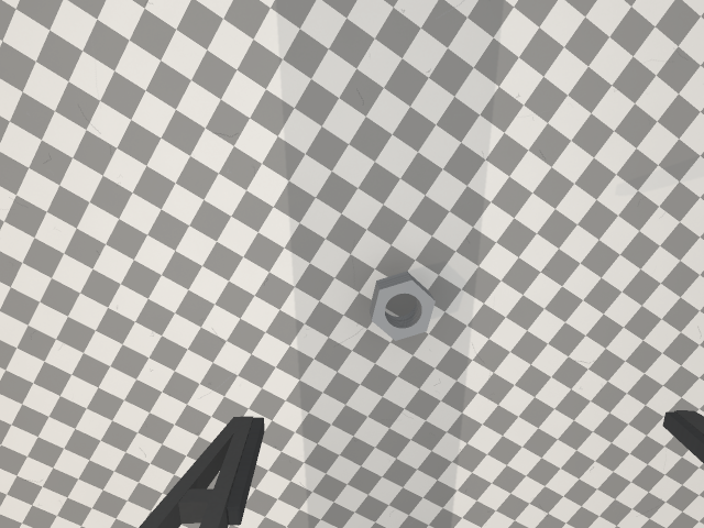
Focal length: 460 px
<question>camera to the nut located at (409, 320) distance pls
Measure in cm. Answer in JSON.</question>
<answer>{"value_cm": 21}</answer>
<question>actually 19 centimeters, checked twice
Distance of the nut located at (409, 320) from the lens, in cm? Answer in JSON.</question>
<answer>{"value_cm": 19}</answer>
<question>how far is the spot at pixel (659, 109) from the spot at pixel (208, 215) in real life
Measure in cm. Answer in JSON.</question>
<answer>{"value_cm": 18.2}</answer>
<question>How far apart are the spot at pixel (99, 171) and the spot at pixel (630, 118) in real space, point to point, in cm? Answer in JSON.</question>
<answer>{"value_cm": 20.7}</answer>
